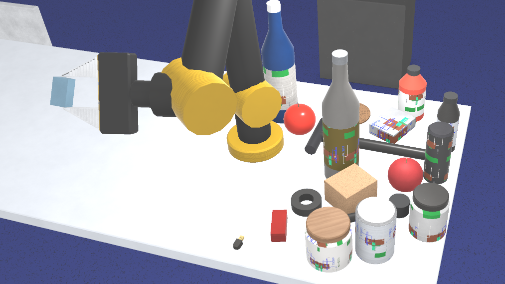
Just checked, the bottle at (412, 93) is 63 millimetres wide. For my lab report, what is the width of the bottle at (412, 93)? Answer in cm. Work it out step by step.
Real size = 6.3 cm (your figure)
No estimate is needed, so the answer is 6.3 cm.
